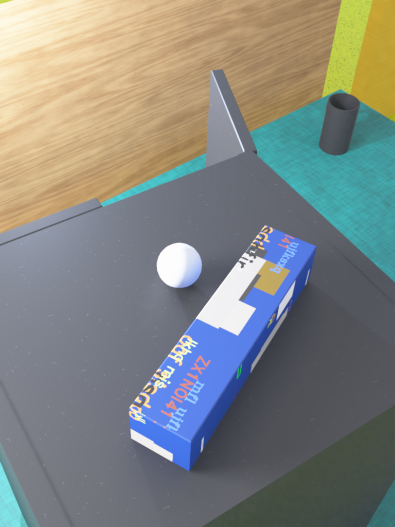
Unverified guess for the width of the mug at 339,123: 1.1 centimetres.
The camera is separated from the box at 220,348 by 43.8 centimetres.
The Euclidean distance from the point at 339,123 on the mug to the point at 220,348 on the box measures 103.8 centimetres.
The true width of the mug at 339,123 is 6.6 centimetres.
